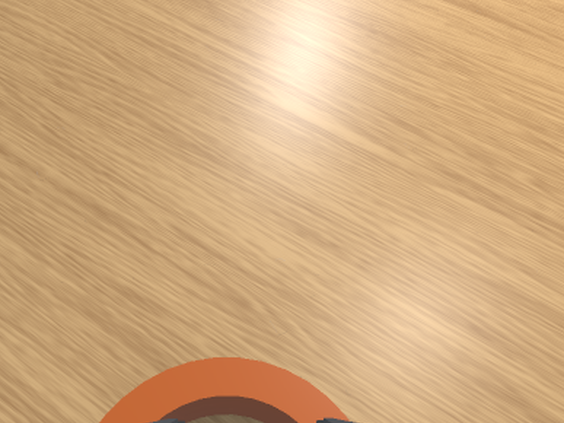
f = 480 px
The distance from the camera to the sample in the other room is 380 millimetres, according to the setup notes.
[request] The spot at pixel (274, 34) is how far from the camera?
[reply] 365 millimetres
